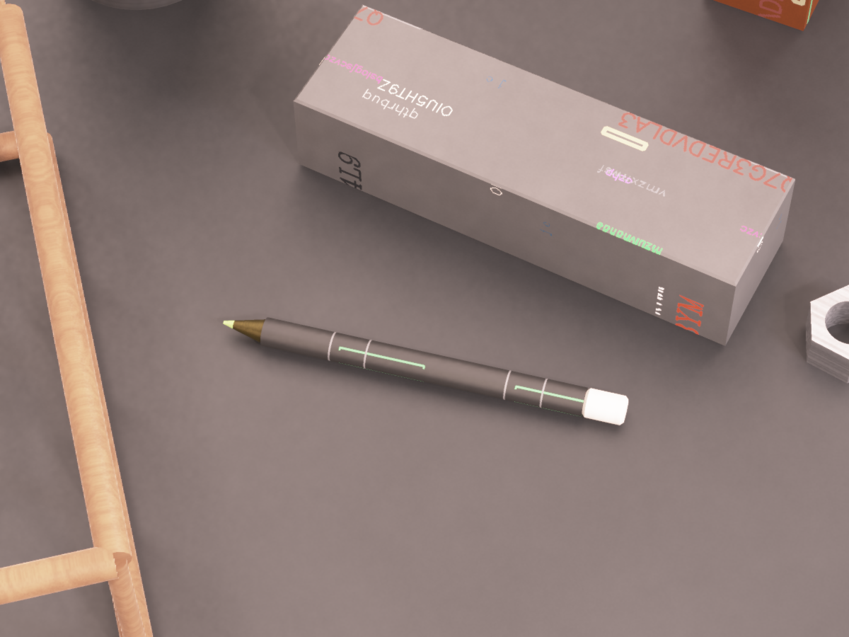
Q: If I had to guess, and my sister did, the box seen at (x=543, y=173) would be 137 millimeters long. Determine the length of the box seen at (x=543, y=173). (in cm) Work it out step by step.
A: Depth ≈ 78.0 cm
Edges: (314, 72), (768, 266)
Apparent span = √((768 - 314)² + (266 - 72)²) = 494 px
Focal length ≈ 2350 px
Physical span = depth × apparent span / focal length = 78.0 × 494 / 2350 = 16.4 cm
